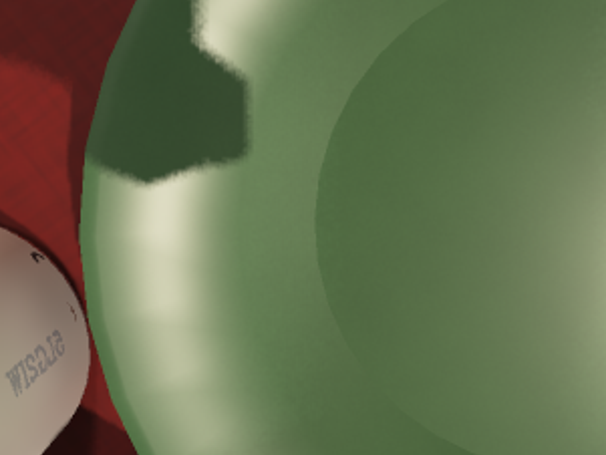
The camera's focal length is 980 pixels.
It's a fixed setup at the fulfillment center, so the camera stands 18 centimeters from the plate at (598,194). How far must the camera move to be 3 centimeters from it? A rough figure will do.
15 centimeters
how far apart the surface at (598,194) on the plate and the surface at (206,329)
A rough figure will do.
approximately 8 centimeters
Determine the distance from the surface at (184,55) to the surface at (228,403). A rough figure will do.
approximately 6 centimeters
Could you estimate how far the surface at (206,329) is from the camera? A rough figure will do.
approximately 19 centimeters
